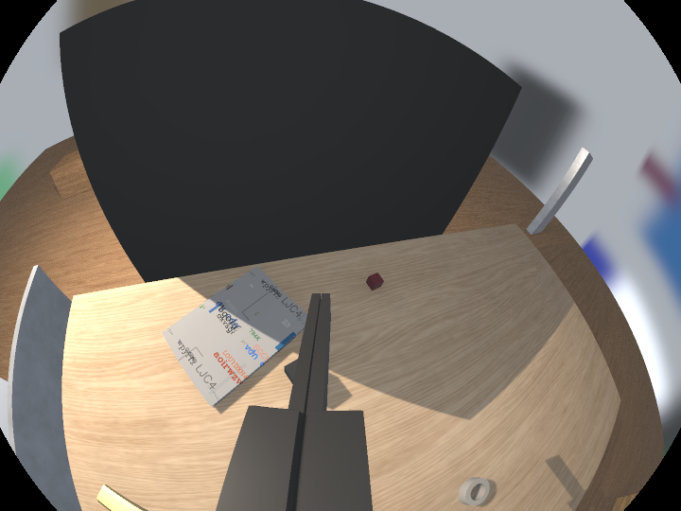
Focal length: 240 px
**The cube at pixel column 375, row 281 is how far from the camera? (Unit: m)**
0.431

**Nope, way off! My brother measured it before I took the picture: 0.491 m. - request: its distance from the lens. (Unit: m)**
0.491

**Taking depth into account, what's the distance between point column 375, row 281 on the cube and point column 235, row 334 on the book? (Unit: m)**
0.295

